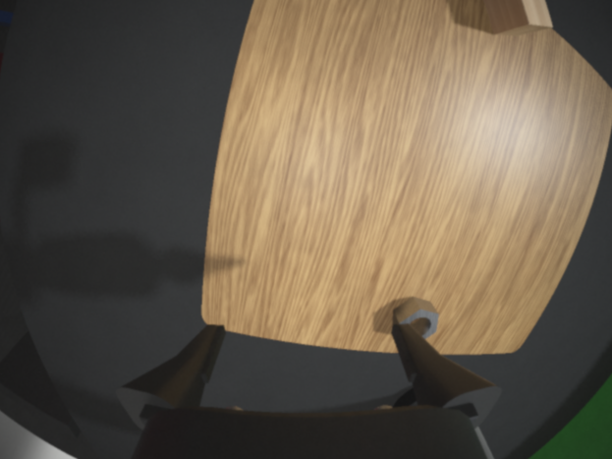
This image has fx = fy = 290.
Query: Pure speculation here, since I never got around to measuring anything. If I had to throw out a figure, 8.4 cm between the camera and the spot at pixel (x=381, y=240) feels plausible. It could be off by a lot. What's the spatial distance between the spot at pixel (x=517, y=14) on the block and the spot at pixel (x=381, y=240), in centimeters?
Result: 17.8cm
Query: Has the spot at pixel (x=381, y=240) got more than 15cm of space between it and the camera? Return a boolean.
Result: True
